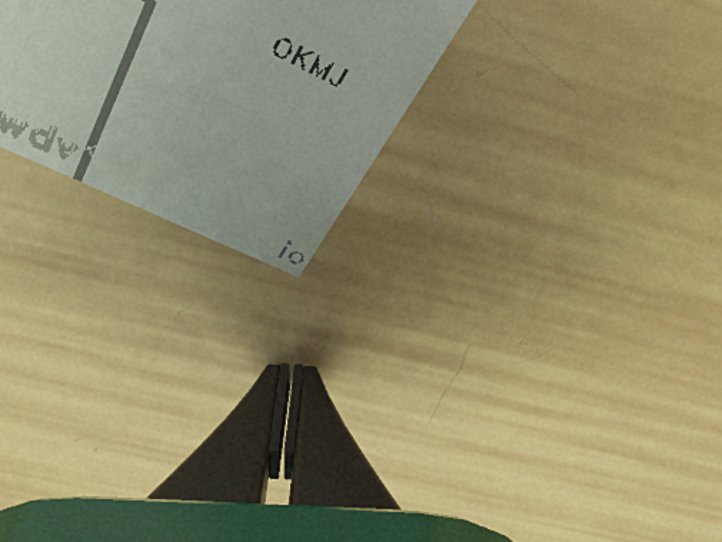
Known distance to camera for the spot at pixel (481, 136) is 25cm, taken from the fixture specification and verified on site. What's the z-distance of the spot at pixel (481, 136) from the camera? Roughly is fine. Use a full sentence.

The depth of the spot at pixel (481, 136) is 25cm.

